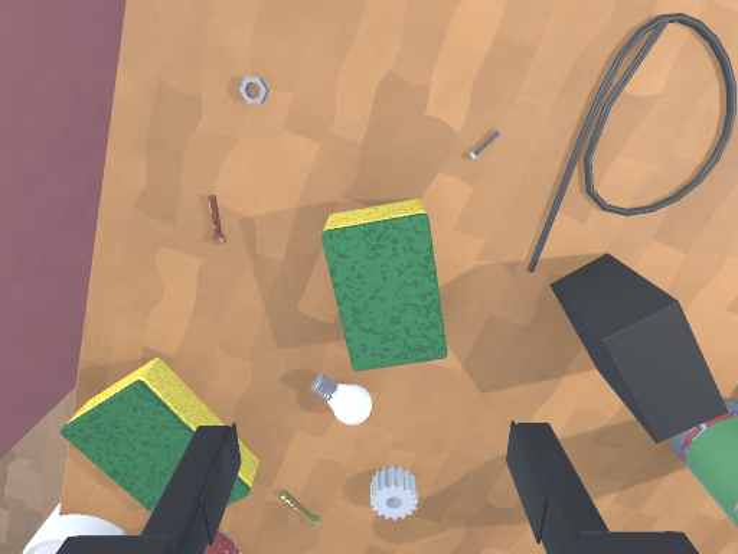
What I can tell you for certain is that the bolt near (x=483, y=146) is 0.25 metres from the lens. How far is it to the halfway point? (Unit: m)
0.125
